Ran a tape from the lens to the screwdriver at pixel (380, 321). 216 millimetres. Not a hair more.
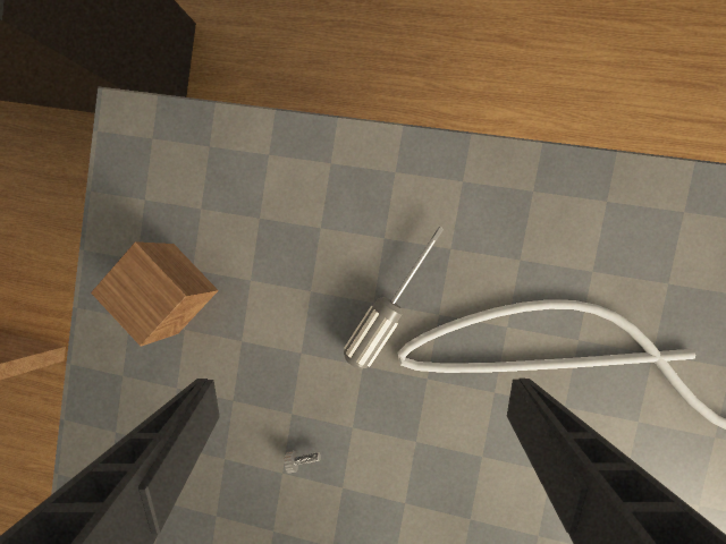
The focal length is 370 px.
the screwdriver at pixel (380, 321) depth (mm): 216
